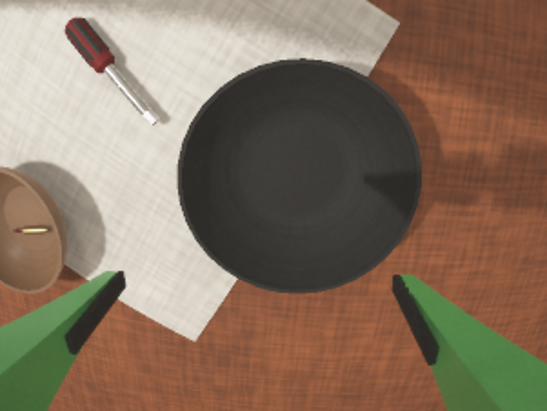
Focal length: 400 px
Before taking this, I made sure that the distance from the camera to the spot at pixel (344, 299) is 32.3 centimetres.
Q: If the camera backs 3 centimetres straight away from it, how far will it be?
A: 35.3 centimetres.
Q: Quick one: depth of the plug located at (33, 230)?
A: 29.5 centimetres.
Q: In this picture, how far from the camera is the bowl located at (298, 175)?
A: 28 centimetres.
